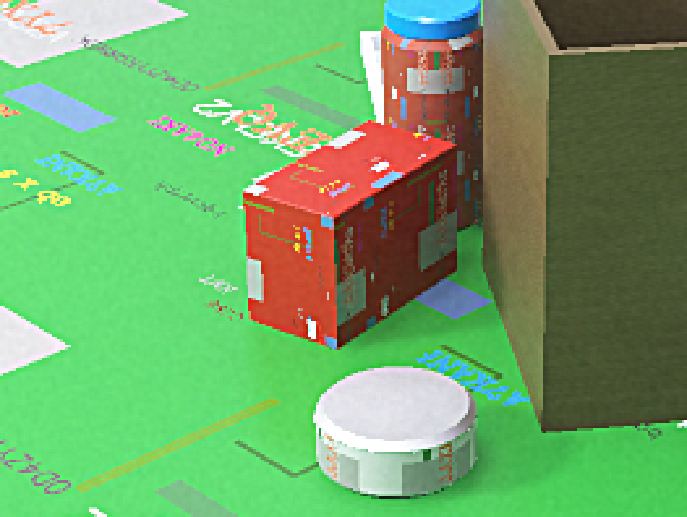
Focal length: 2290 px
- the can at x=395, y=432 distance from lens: 1.174 m.
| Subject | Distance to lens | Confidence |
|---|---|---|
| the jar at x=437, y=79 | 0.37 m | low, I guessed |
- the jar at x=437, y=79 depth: 1.4 m.
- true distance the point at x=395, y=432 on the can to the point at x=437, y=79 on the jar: 0.303 m.
